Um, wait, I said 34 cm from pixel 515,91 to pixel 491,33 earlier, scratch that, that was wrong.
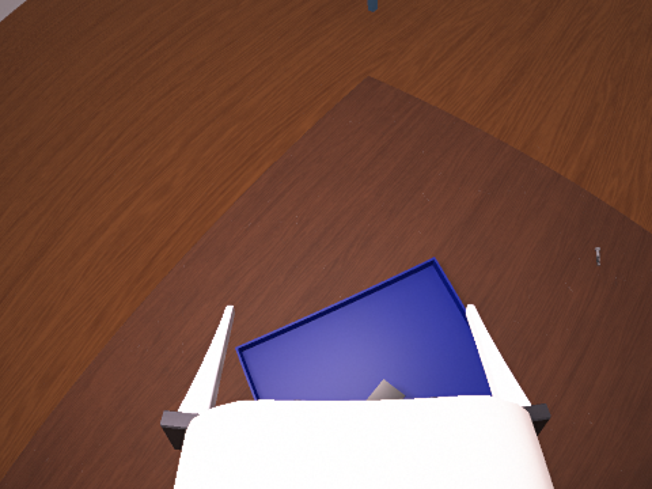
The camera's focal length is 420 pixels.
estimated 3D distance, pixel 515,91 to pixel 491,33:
40.2 cm
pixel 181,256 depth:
128.9 cm
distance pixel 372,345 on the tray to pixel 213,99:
142.9 cm
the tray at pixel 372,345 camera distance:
48 cm
